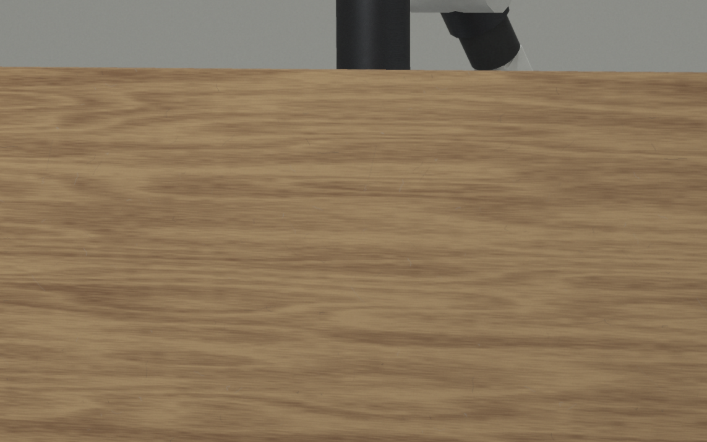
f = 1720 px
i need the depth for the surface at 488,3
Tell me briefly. 197.1 cm, roughly.
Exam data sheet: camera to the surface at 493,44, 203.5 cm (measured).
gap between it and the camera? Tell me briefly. The depth is 203.5 cm.
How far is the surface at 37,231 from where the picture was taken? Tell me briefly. 95.9 cm from the camera.
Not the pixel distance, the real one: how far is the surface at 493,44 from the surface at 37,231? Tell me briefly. It comes to 114.9 cm.
